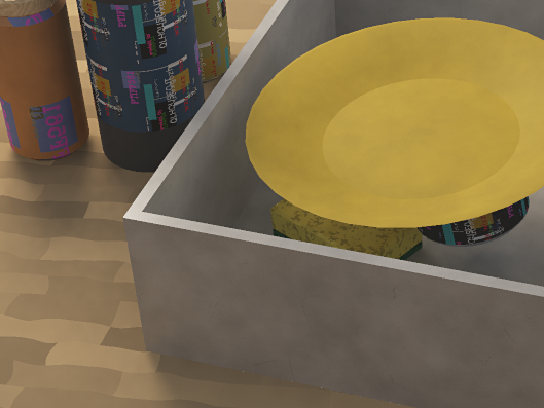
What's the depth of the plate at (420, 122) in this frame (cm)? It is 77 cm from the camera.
77 cm

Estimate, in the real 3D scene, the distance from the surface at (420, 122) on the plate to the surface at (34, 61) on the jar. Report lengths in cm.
approx. 22.1 cm

